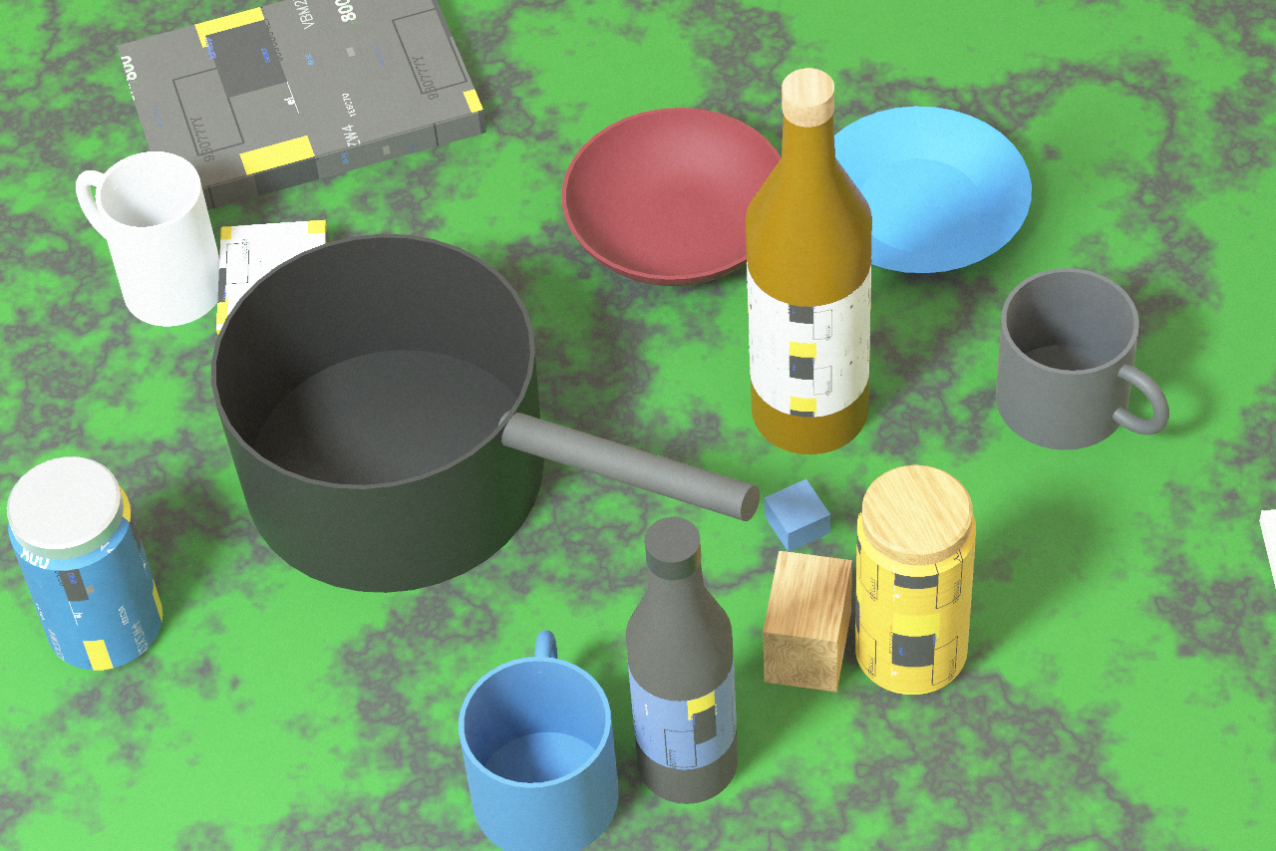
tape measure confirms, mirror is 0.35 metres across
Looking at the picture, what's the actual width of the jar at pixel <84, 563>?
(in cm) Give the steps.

Depth ≈ 178.9 cm
Endpoints: (26, 582), (141, 544)
Size in the image = √((141 − 26)² + (582 − 544)²) = 121 px
Focal length ≈ 3010 px
True size = depth × size in the image ÷ focal length = 178.9 × 121 ÷ 3010 = 7.2 cm
